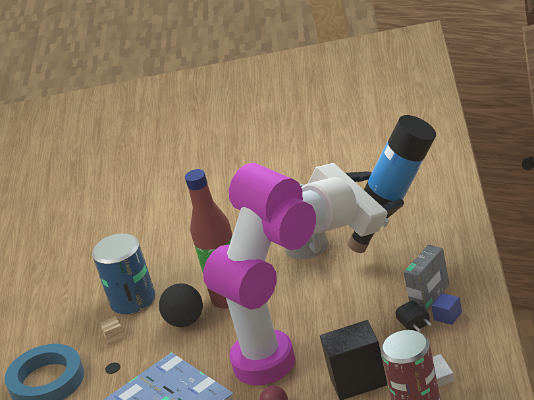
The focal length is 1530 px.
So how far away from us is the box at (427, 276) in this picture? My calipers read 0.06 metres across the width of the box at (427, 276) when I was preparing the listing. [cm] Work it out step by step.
Physical span = 6.0 cm (as stated)
Endpoints: (408, 298), (444, 257)
Span in the image = sqrt((444 - 408)^2 + (298 - 257)^2) = 55 px
Depth = focal length * physical span / span in the image = 1530 * 6.0 / 55 = 166.9 cm
